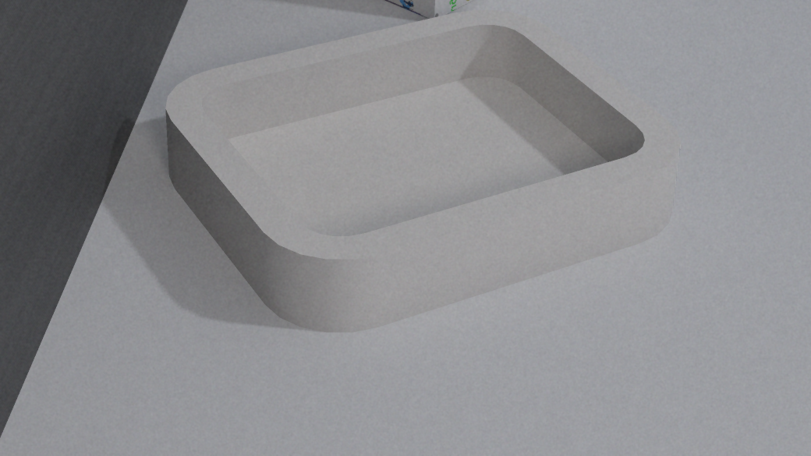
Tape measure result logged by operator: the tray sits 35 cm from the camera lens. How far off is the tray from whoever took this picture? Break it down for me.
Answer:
Depth = 35.0 cm (given)
There's nothing to calculate: the depth is 35.0 cm.
